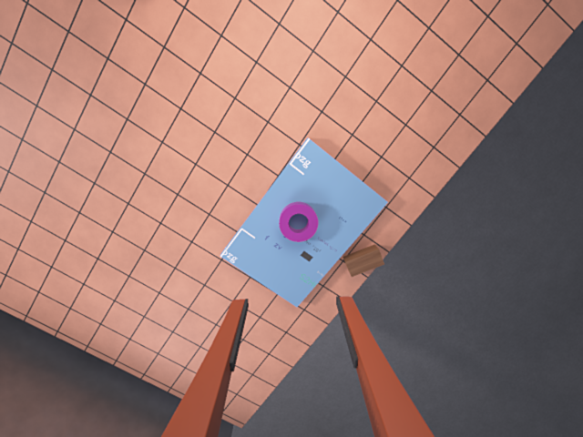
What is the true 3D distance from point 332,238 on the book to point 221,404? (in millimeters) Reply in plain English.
A straight line from point 332,238 on the book to point 221,404 would be 372 millimetres long.
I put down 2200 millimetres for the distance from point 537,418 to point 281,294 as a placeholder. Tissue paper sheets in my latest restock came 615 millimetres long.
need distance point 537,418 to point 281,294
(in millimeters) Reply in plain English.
Between point 537,418 and point 281,294, the distance is 2380 millimetres.
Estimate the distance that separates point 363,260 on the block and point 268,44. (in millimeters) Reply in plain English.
Straight-line distance, point 363,260 on the block to point 268,44: 364 millimetres.
